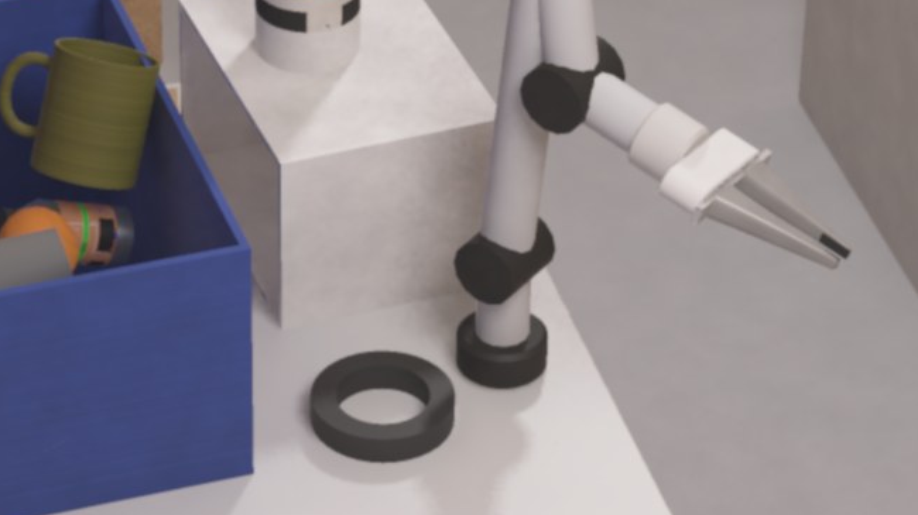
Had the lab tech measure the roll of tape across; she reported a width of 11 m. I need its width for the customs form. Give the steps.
11 m can't be right, so I'll go by the picture.
Depth ~ 357.7 cm
Endpoints: (311, 406), (454, 406)
Span in the image = 454 - 311 = 143 px
Focal length ~ 4500 px
Physical span = depth * span in the image / focal length = 357.7 * 143 / 4500 = 11.4 cm
